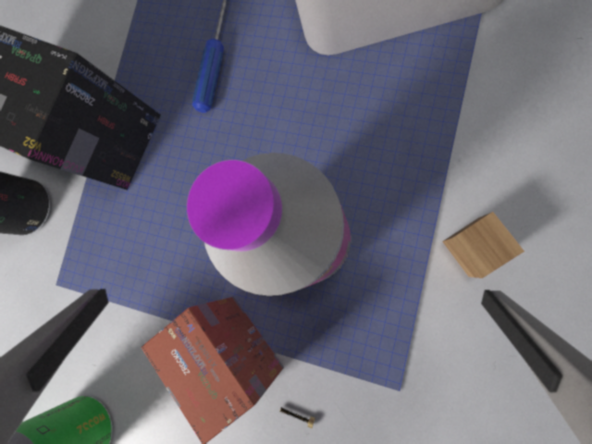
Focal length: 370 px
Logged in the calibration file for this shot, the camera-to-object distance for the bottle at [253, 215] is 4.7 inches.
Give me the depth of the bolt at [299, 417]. 10.9 inches
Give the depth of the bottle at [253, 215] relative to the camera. 4.7 inches
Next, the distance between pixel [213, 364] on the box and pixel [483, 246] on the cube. 7.4 inches
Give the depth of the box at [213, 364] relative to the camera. 8.5 inches
